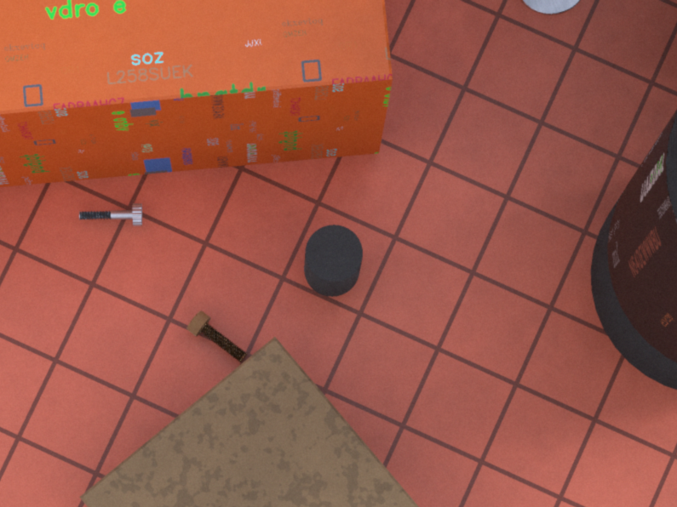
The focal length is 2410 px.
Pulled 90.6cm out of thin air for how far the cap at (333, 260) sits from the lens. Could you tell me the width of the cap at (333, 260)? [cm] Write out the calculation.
Distance from the camera ≈ 74.1 cm
Edges: (305, 255), (360, 265)
Apparent size = √((360 - 305)² + (265 - 255)²) = 56 px
True size = distance from the camera · apparent size / focal length = 74.1 · 56 / 2410 = 1.7 cm
